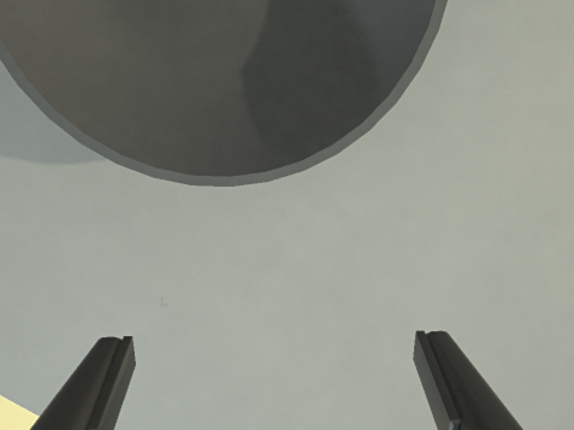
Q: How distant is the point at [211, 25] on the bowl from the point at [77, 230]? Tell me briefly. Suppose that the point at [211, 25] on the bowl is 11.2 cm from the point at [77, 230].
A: 11.2 cm
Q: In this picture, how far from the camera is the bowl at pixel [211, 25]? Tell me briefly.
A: Depth: 23.1 cm.
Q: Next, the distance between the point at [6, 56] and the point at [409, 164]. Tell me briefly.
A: Straight line: 16.7 cm.
